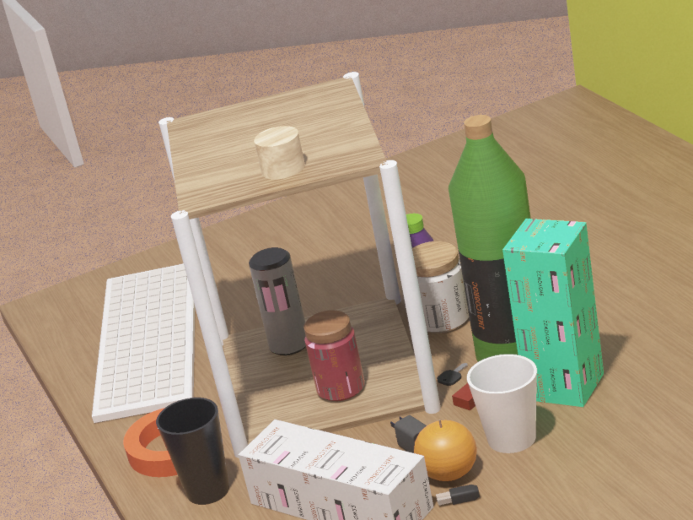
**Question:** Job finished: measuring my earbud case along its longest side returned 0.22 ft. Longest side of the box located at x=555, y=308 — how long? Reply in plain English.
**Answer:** My estimate is 0.7 ft.

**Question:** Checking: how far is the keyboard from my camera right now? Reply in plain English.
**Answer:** It's 7.2 ft away.

